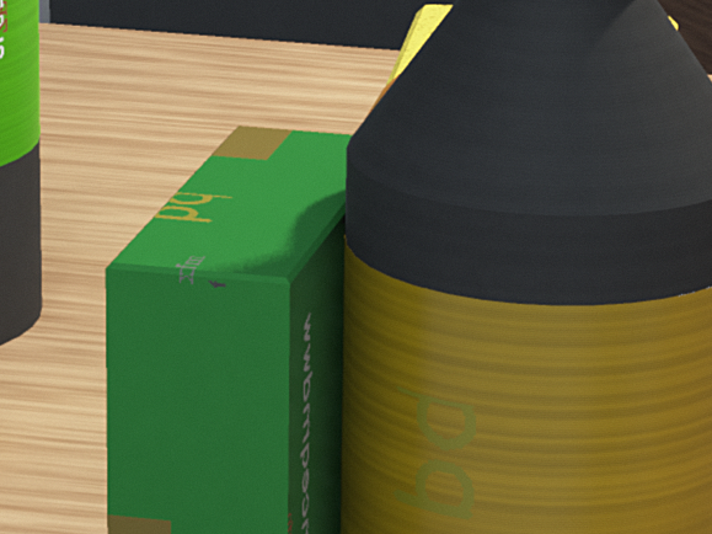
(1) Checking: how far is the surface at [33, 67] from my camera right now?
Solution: About 80.9 cm
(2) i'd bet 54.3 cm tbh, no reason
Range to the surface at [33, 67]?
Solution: About 80.9 cm
